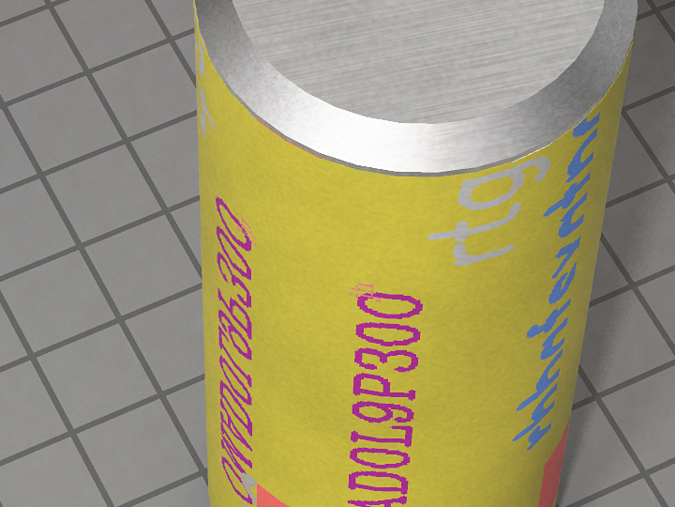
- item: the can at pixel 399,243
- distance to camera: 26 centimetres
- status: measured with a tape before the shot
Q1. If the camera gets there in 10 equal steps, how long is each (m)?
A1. That comes to 0.026m.

